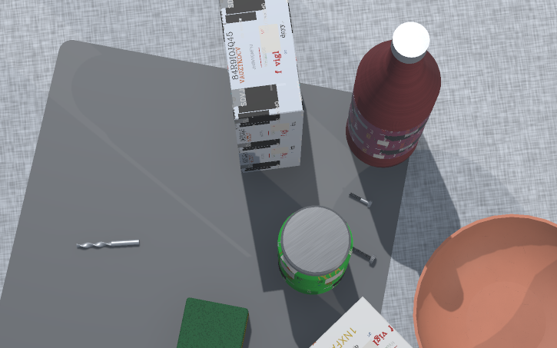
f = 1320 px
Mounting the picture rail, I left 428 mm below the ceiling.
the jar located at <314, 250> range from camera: 1205 mm
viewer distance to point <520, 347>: 1312 mm
